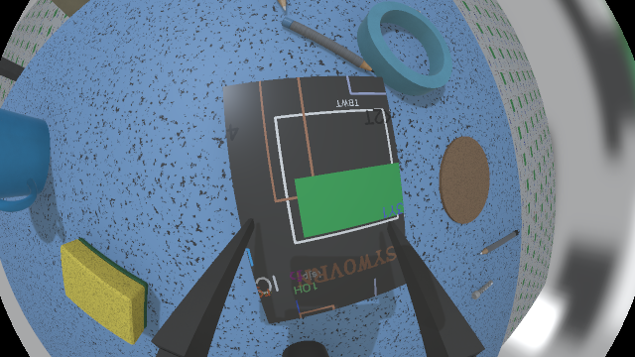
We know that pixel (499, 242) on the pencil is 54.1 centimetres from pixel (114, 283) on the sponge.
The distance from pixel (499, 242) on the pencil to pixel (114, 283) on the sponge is 54.1 centimetres.
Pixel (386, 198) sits 19.7 centimetres from the camera.
